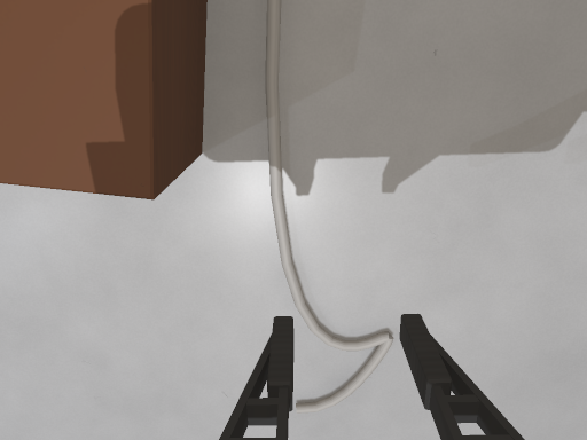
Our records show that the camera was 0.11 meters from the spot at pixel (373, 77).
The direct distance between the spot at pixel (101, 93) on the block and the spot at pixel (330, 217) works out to 0.073 meters.
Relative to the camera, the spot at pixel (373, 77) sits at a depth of 0.11 meters.
